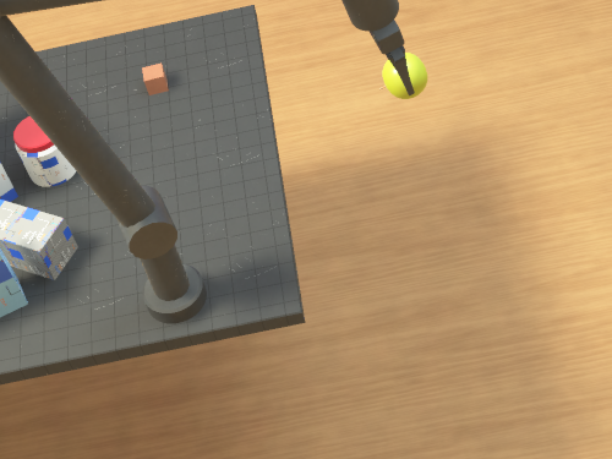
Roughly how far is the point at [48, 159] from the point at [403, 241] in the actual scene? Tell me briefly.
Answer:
Approximately 0.96 m.
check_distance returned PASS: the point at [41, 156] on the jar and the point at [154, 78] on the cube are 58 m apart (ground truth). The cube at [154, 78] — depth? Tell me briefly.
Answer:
About 2.19 m.
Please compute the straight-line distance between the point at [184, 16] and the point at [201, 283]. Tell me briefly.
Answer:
roughly 1.63 m
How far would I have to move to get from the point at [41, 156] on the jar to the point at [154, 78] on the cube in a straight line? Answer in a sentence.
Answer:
58 m can't be right. It looks like about 0.26 m.
